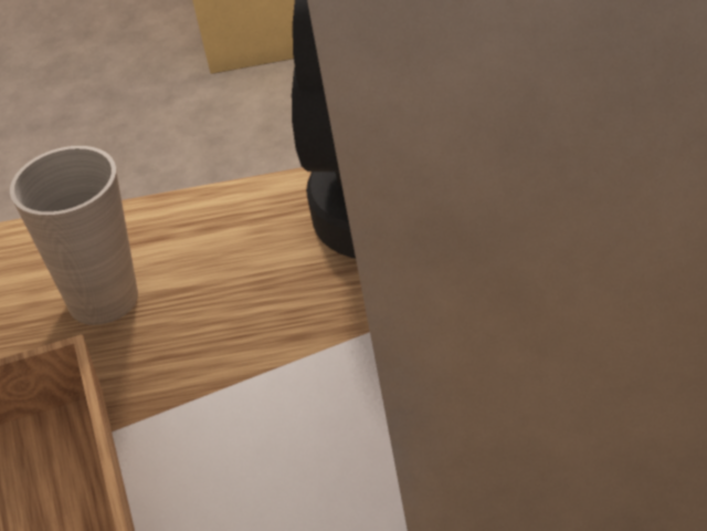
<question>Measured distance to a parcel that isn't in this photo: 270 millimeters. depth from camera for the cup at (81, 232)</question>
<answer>1074 millimeters.</answer>
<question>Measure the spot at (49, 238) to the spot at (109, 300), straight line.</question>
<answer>74 millimeters.</answer>
